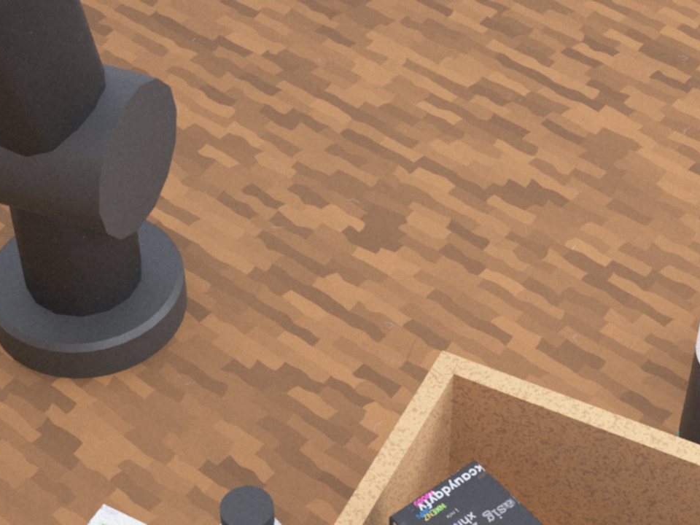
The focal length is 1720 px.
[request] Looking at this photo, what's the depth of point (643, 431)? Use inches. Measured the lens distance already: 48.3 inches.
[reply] It's 48.3 inches.
